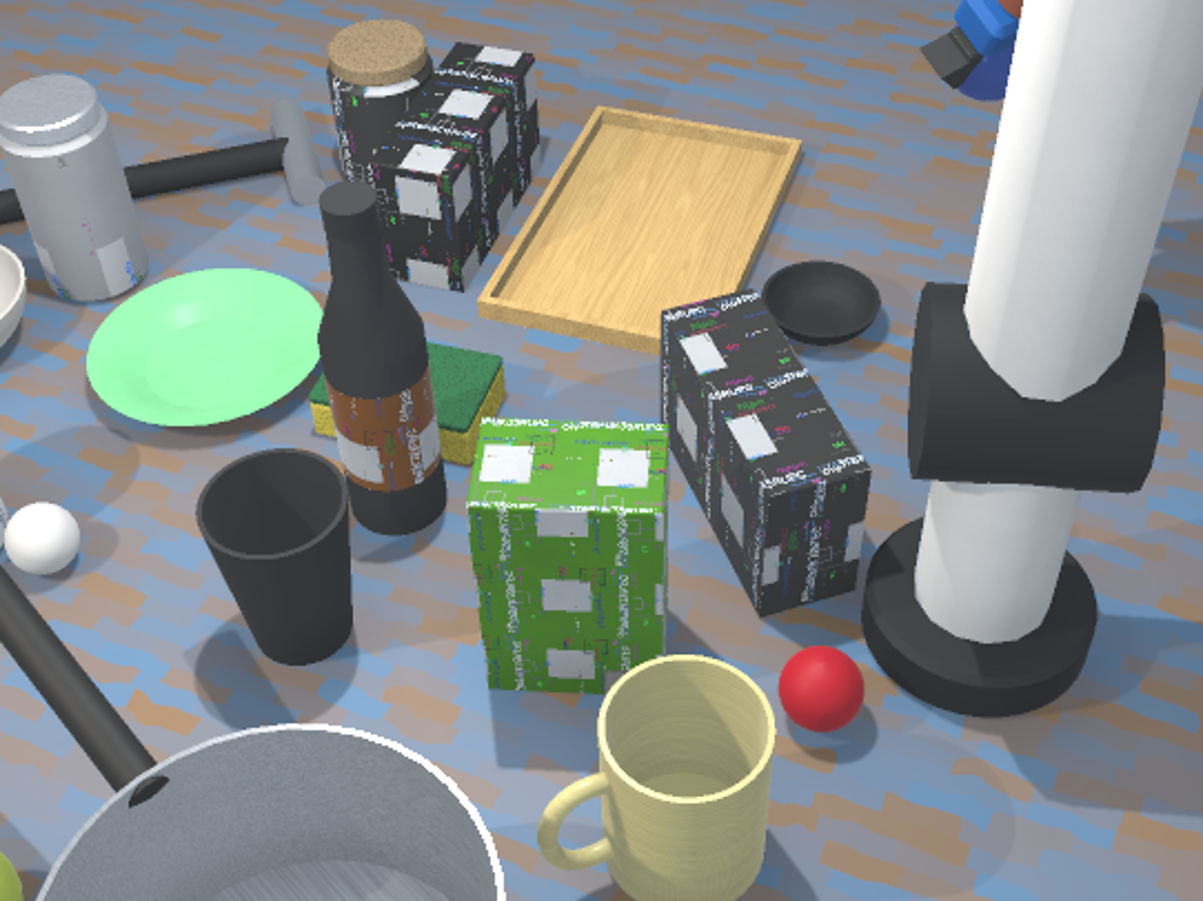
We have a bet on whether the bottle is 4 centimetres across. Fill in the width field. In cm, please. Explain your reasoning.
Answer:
Distance ~ 86.5 cm
Endpoints: (325, 368), (425, 348)
Apparent size = sqrt((425 - 325)**2 + (368 - 348)**2) = 102 px
Focal length ~ 1560 px
Actual size = distance * apparent size / focal length = 86.5 * 102 / 1560 = 5.7 cm
